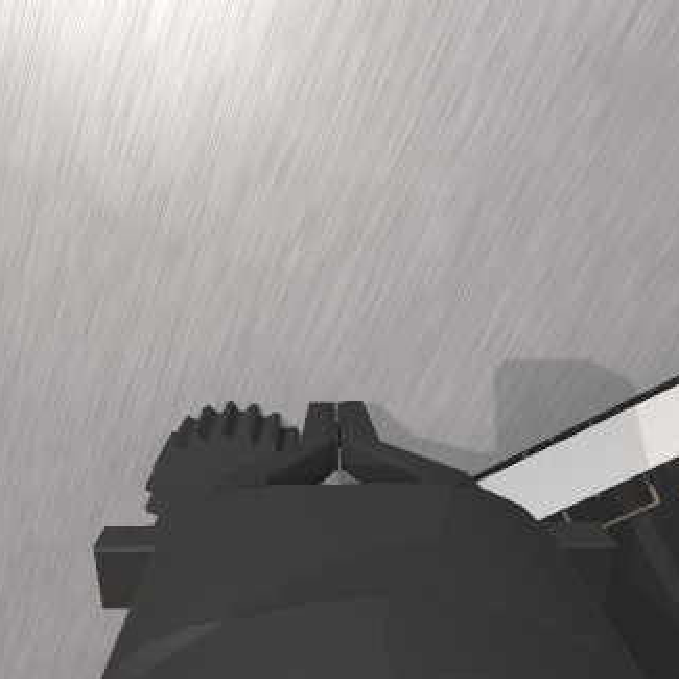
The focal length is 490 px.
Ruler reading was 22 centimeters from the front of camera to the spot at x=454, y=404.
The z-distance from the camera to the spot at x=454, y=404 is 22 centimeters.
